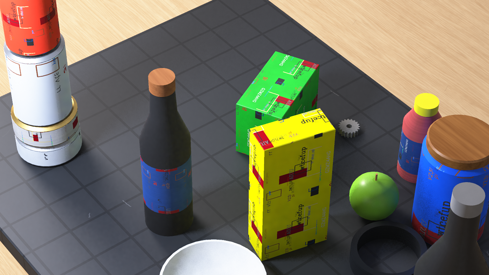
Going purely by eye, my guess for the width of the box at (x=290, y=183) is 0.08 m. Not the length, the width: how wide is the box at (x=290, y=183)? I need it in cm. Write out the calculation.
Distance from the camera ~ 137.9 cm
Edge pixels: (249, 184), (331, 185)
Size in pixels = sqrt((331 - 249)**2 + (185 - 184)**2) = 82 px
Focal length ~ 1190 px
True size = distance from the camera * size in pixels / focal length = 137.9 * 82 / 1190 = 9.5 cm
